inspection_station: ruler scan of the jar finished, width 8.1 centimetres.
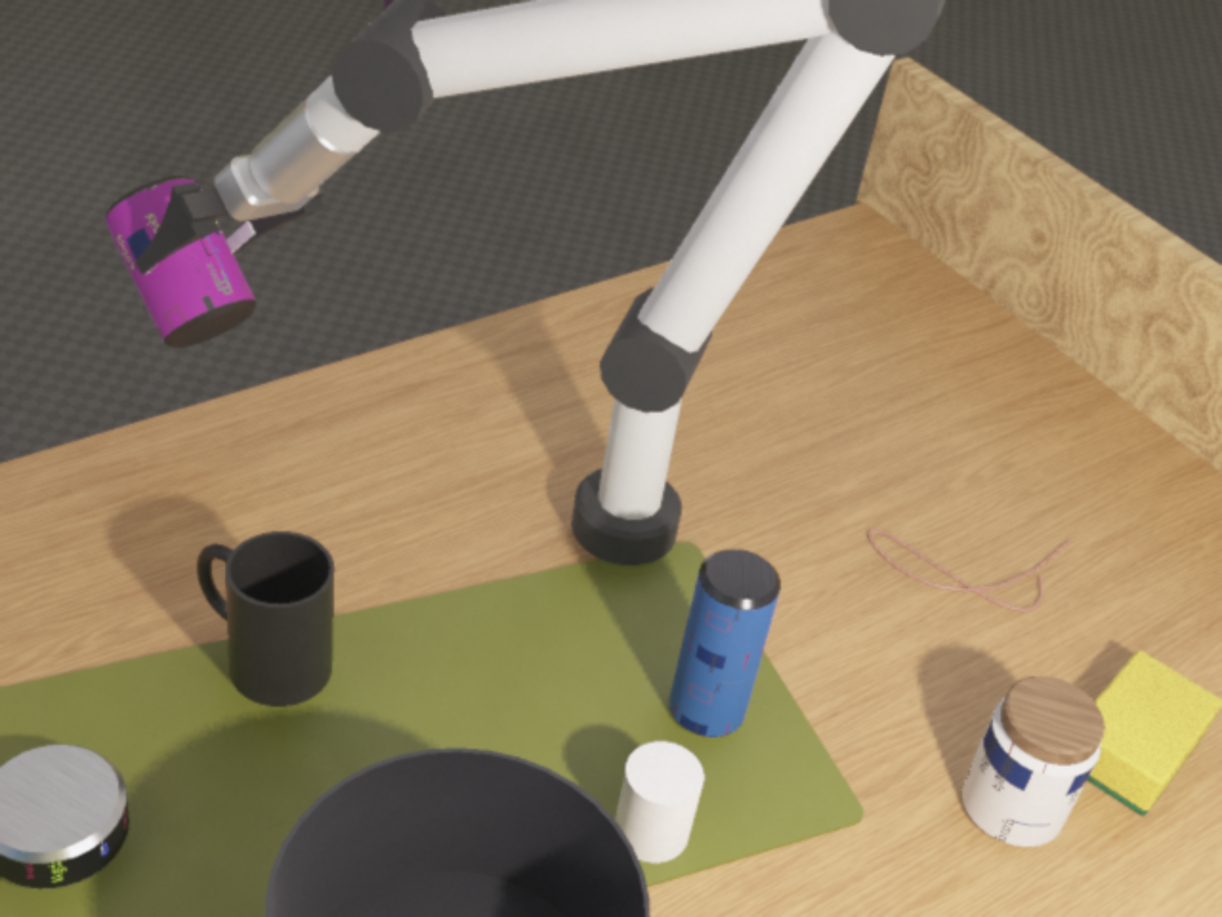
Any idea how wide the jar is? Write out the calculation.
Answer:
Physical span = 8.1 cm, as given
No estimate is needed, so the answer is 8.1 cm.
